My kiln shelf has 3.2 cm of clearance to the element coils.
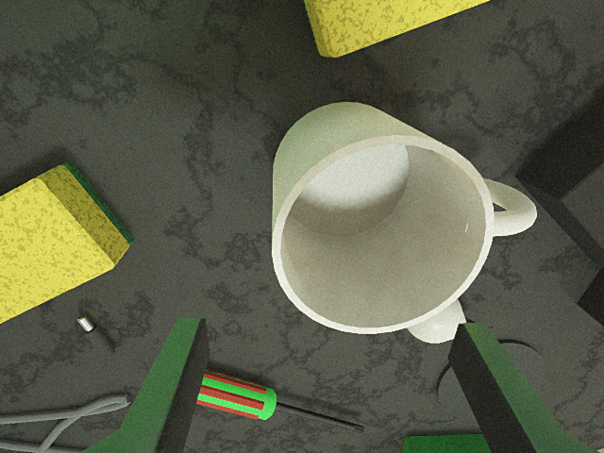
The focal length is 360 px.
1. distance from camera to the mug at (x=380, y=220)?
21.7 cm
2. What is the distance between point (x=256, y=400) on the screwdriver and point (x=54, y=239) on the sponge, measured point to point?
16.9 cm
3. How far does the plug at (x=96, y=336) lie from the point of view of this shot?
23.6 cm
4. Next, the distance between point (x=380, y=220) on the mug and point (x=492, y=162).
7.3 cm
